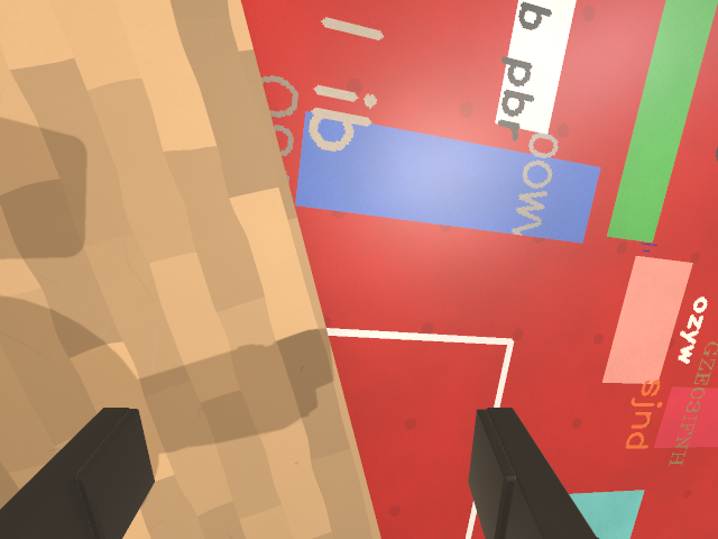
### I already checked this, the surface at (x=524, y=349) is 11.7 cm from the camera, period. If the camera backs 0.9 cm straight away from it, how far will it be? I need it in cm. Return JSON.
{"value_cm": 12.6}

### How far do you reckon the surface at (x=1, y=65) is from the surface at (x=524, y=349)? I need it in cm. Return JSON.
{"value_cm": 13.6}

